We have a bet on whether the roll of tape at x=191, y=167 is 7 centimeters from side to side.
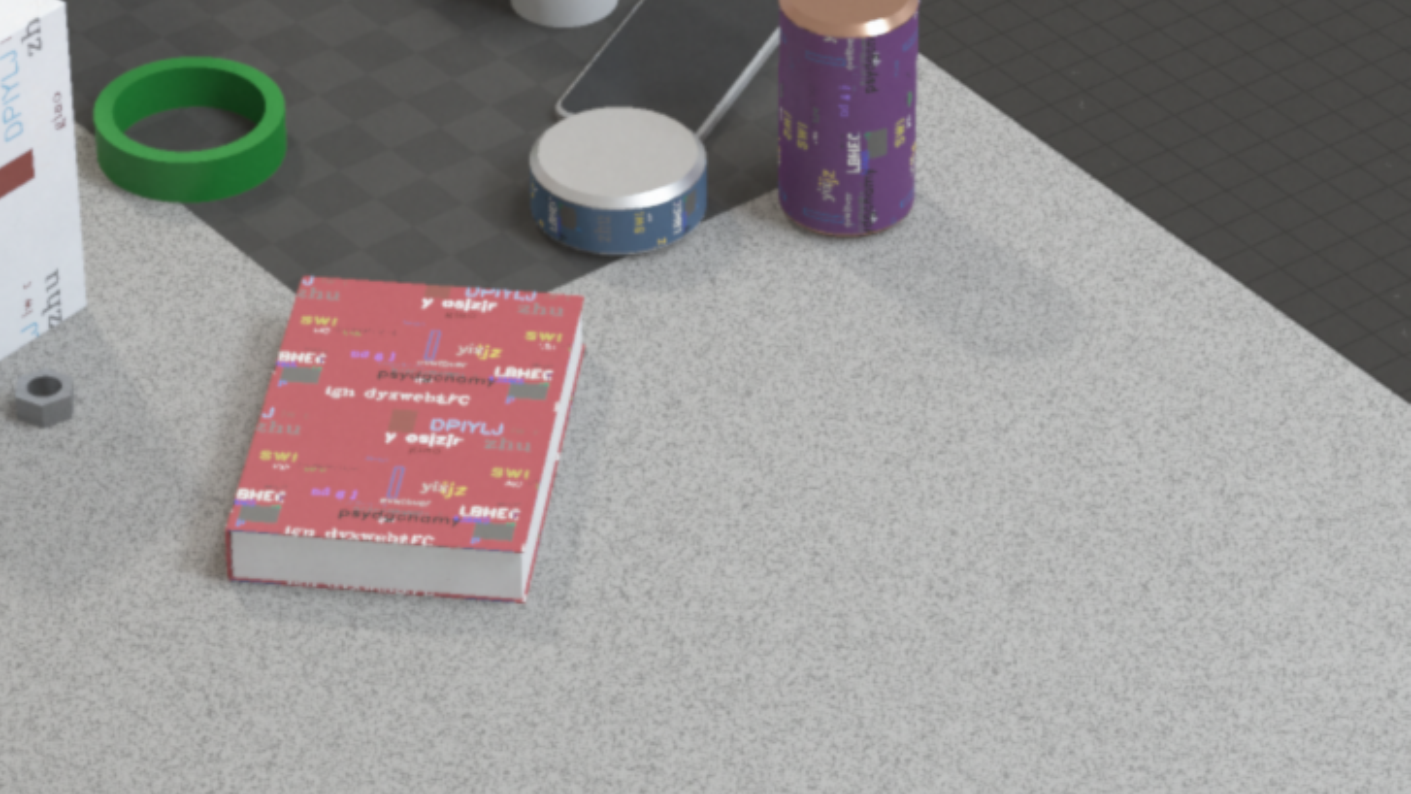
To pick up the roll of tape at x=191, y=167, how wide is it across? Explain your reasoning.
Depth: about 298.0 cm
Opposite edges: (95, 135), (285, 124)
Span in the image = sqrt((285 - 95)^2 + (135 - 124)^2) = 190 px
Focal length: about 6090 px
Physical span = depth * span in the image / focal length = 298.0 * 190 / 6090 = 9.3 cm
